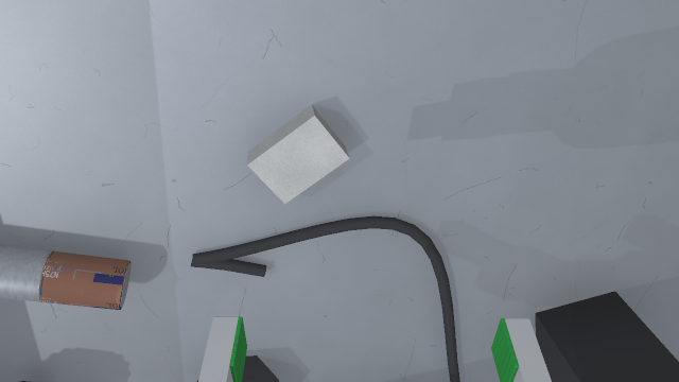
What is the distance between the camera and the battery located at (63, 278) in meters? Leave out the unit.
0.207
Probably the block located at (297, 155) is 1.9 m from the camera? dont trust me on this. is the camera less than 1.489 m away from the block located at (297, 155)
yes
